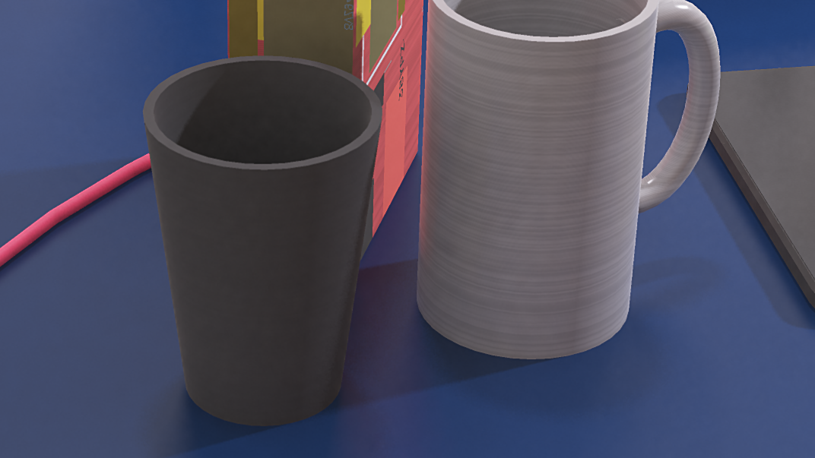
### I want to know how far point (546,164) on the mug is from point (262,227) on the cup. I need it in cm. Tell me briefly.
Roughly 9.3 cm.

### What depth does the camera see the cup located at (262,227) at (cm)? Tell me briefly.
Maybe 65.5 cm.

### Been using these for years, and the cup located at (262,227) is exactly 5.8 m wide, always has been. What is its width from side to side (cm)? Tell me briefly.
That 5.8 m doesn't fit this picture. I'd estimate 5.8 cm.

